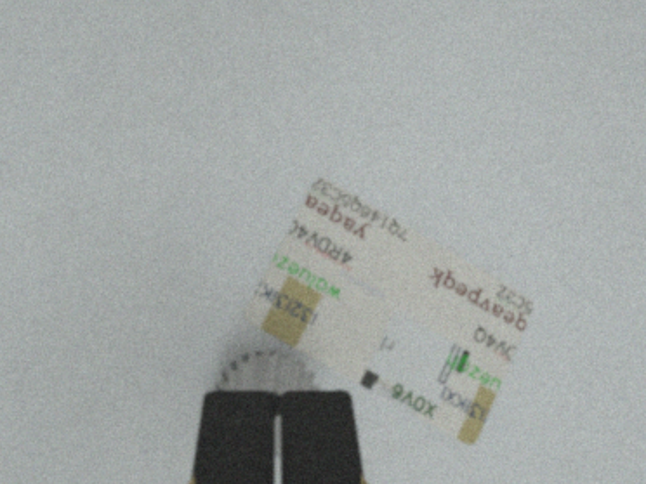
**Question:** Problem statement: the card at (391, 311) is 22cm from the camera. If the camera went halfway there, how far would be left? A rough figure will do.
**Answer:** 11cm

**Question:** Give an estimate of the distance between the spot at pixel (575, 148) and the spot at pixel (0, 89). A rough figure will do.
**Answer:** around 17cm

